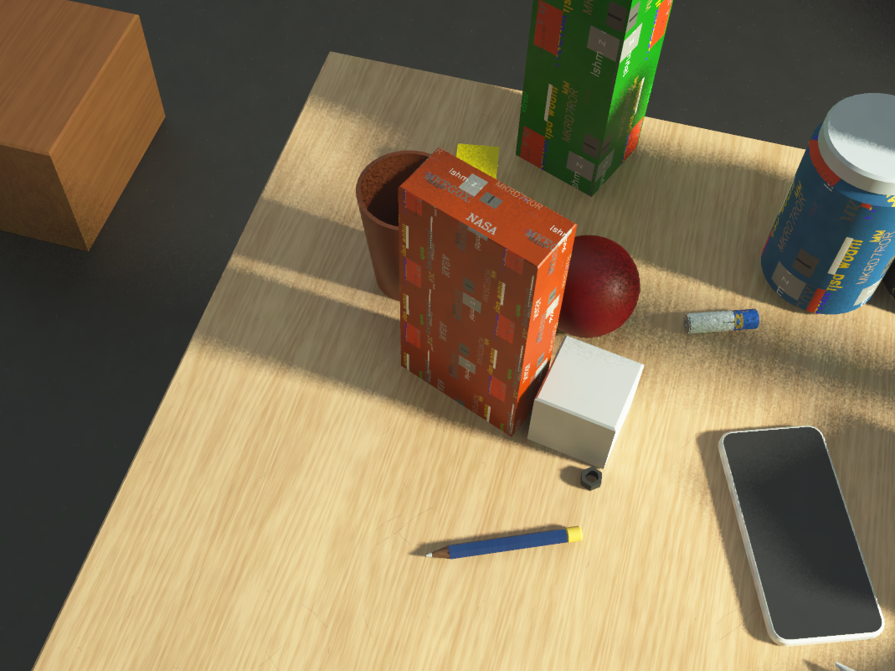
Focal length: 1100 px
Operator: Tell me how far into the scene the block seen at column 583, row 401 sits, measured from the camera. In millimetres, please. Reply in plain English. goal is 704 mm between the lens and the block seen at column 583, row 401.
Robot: Close to 691 mm.
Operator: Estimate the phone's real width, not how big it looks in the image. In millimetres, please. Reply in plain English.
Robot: 72 mm, roughly.
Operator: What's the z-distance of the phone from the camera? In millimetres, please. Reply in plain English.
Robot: 692 mm.
